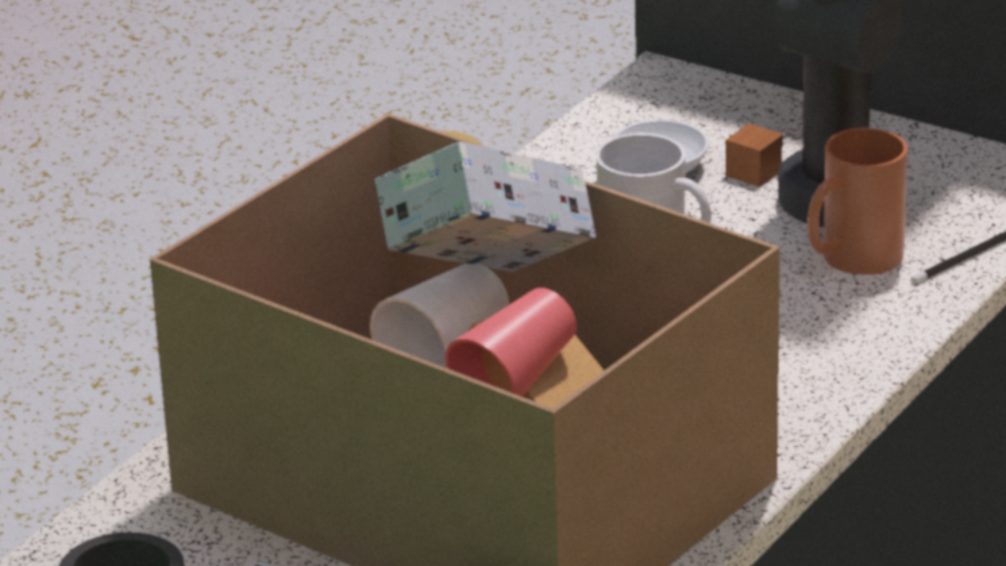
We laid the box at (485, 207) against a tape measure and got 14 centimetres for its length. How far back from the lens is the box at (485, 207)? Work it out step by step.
Real size ≈ 14.0 cm (given)
Edge pixels: (377, 187), (593, 226)
Size in the image = √((593 - 377)² + (226 - 187)²) = 219 px
Focal length ≈ 3830 px
Distance from the camera = focal length · real size / size in the image = 3830 · 14.0 / 219 = 244.8 cm
